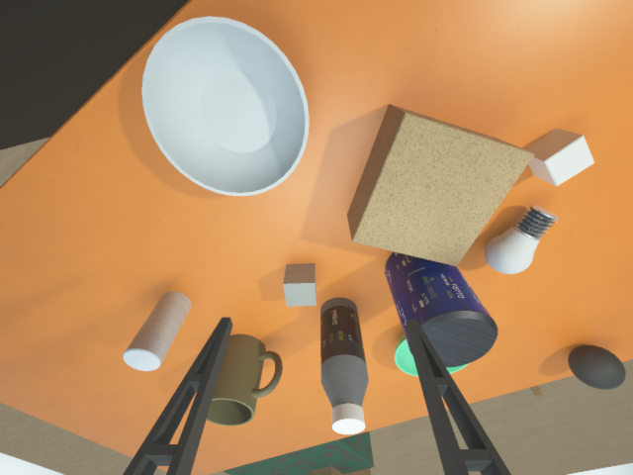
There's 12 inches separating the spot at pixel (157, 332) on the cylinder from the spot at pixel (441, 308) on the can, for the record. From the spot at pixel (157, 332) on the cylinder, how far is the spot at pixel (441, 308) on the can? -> 12 inches
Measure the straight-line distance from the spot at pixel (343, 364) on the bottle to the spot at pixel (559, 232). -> 11.4 inches
